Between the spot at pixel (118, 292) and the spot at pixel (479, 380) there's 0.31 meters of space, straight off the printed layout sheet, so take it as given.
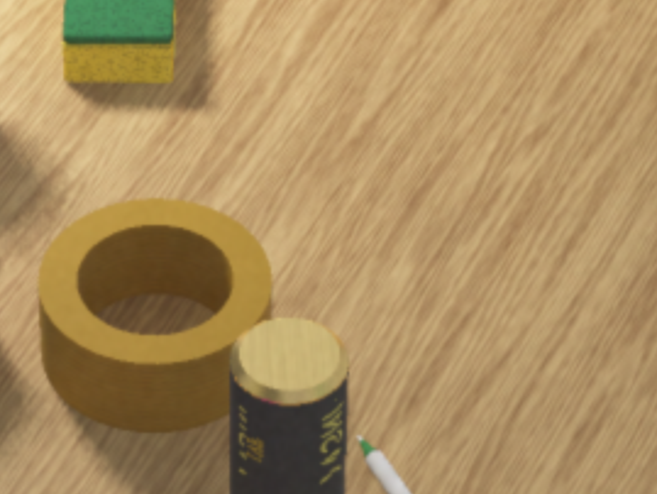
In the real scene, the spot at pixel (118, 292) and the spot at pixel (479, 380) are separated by 0.31 meters, point to point.
